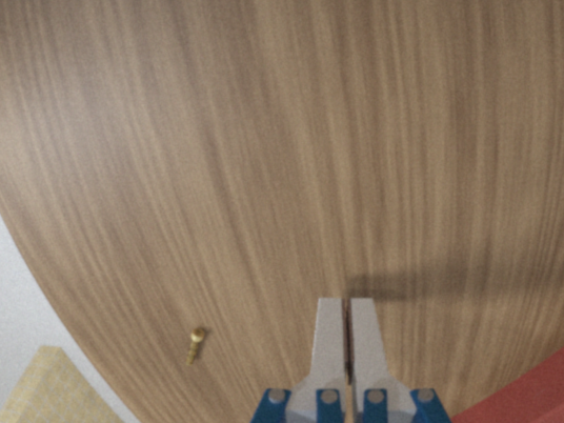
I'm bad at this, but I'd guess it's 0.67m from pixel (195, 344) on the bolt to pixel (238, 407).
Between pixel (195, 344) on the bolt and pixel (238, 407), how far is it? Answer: 0.07m.
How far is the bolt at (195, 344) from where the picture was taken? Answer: 0.17m.
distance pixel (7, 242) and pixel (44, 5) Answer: 1.24m.
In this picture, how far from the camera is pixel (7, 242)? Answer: 1m.
